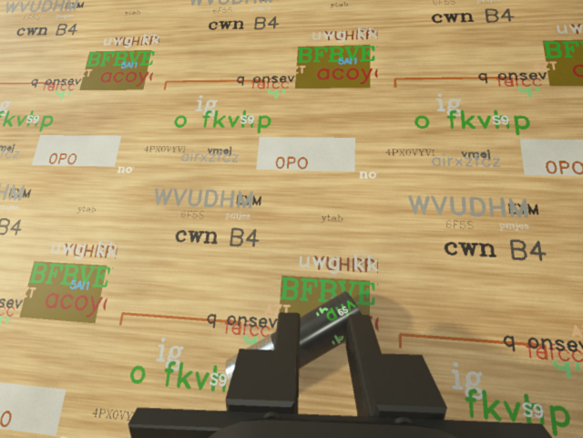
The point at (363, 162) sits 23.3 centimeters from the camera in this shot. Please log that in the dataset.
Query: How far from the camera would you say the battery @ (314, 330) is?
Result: 18.3 centimeters
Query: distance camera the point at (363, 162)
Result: 23.3 centimeters
